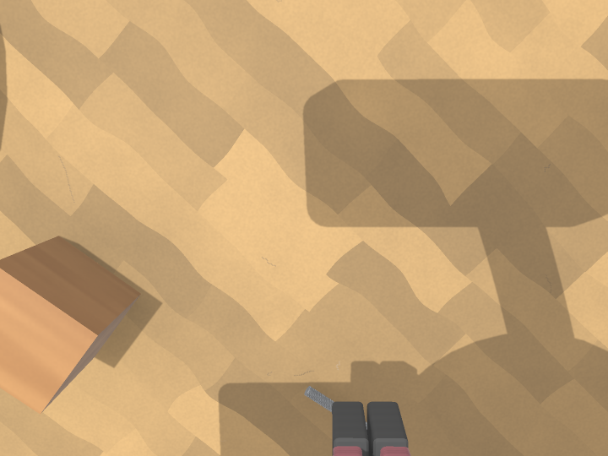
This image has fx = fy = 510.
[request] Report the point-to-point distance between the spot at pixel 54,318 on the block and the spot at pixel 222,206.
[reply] Around 1.9 in
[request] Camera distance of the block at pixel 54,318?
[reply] Around 4.4 in
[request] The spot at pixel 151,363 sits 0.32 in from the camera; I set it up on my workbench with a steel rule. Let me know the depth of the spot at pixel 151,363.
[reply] 0.32 in can't be right. It looks like about 5.7 in.
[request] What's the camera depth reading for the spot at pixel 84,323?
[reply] Around 4.4 in
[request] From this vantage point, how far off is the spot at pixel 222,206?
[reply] Around 5.4 in
